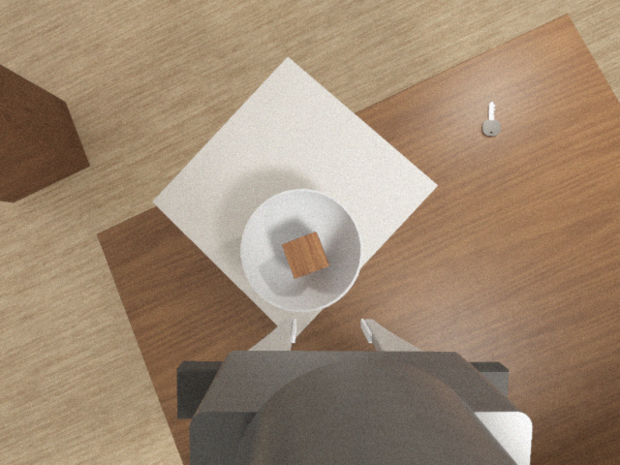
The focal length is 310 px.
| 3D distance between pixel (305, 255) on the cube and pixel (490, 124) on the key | 0.367 meters |
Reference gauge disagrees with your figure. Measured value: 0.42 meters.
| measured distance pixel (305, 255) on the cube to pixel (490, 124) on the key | 0.42 meters |
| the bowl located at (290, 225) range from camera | 0.576 meters |
